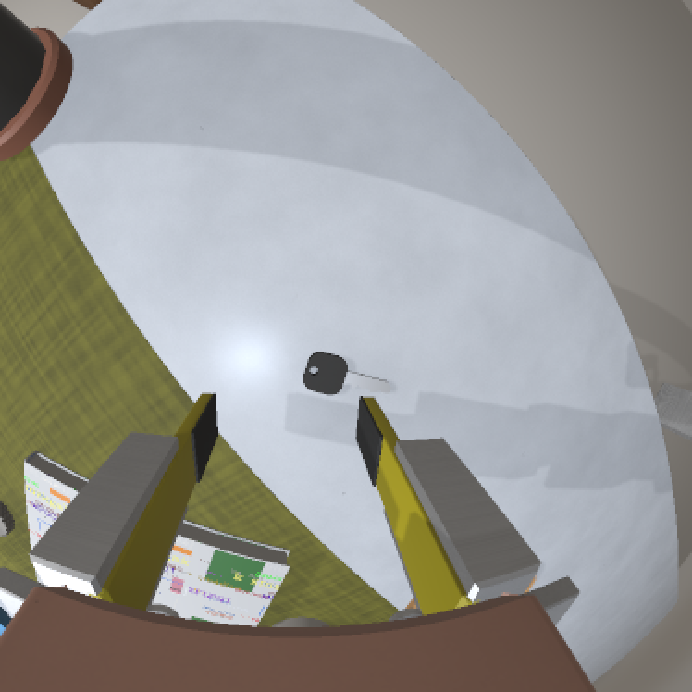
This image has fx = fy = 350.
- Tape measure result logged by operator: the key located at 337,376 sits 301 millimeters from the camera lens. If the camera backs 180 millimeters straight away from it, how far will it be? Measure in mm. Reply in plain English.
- That would be 481 millimeters.
